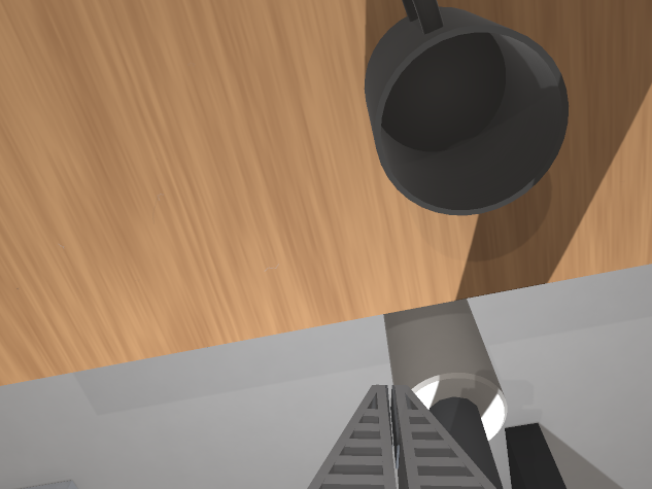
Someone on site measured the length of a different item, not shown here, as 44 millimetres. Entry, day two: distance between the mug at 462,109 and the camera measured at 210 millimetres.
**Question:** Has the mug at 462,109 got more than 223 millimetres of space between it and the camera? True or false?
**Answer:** false

